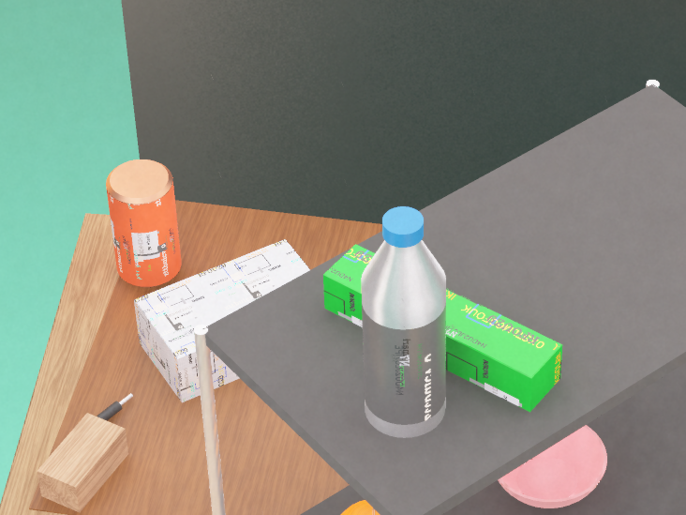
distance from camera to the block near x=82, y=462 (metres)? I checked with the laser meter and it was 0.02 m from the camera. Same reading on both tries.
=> That 0.02 m doesn't fit this picture. I'd estimate 2.13 m.
